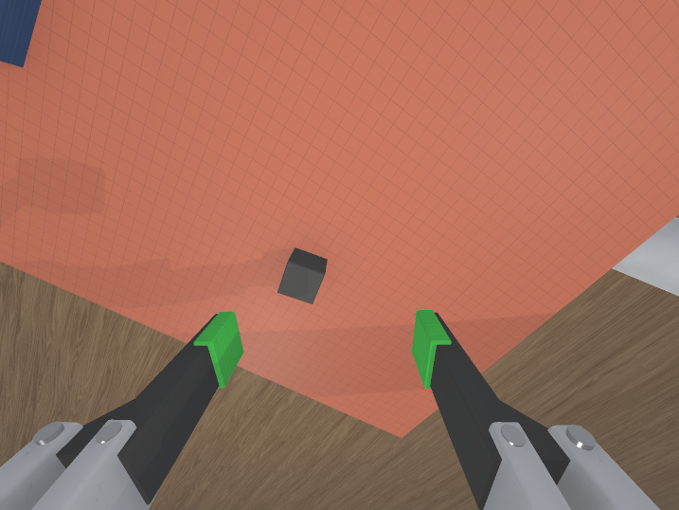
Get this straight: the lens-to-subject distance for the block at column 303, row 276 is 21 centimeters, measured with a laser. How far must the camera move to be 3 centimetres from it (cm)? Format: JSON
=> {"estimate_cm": 18}
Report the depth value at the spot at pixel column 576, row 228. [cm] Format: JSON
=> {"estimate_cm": 22.4}
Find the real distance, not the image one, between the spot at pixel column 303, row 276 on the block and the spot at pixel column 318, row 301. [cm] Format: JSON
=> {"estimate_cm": 6.3}
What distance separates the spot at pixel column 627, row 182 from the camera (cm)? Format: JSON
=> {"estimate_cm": 20.7}
